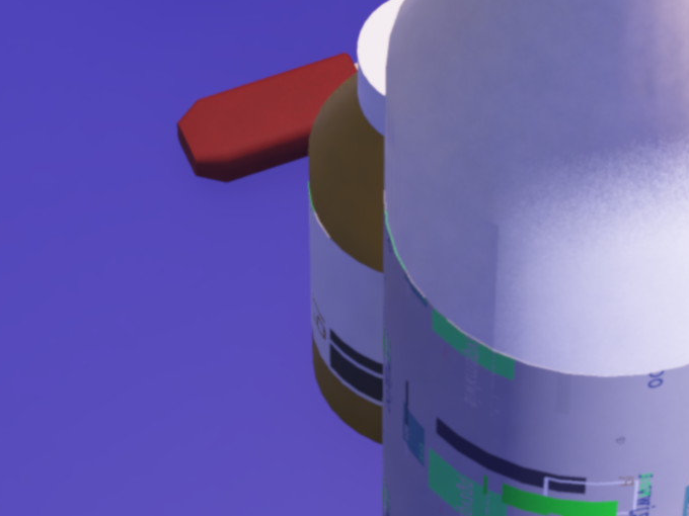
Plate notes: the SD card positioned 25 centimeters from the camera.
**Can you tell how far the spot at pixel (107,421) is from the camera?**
Approximately 85.7 centimeters

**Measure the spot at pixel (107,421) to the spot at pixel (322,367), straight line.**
Approximately 4.7 centimeters

